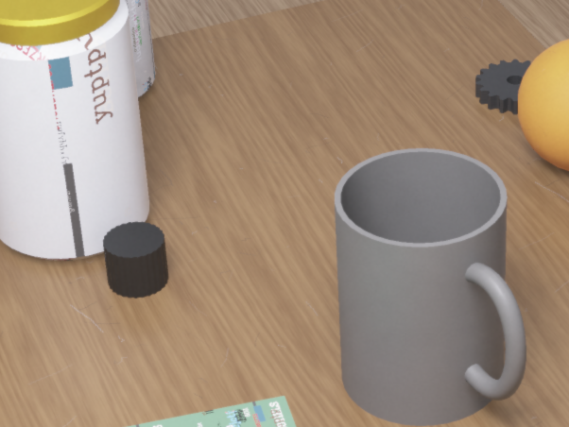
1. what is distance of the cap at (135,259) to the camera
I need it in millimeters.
1042 millimetres
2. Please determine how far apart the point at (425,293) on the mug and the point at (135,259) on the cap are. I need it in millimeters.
194 millimetres
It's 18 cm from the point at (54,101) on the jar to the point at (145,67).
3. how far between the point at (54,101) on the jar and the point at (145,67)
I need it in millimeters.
180 millimetres
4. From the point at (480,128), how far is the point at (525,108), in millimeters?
65 millimetres
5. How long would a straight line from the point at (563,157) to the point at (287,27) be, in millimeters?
238 millimetres
